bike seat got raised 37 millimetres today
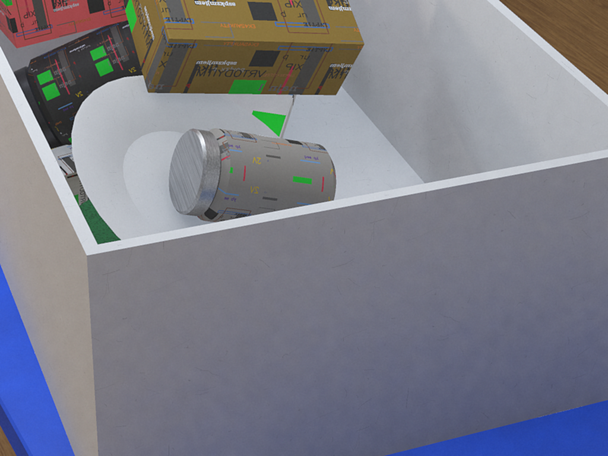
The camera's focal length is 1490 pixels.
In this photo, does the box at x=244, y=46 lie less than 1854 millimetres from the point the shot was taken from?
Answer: Yes
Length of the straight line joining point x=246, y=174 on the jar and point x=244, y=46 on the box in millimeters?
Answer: 126
